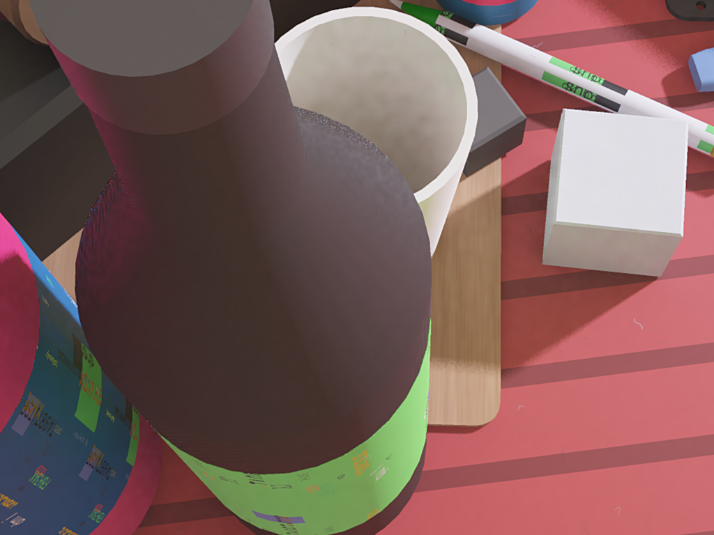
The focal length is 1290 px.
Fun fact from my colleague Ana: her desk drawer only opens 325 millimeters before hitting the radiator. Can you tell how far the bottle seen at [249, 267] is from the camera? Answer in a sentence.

In camera coordinates, the bottle seen at [249, 267] has a depth of 224 millimeters.

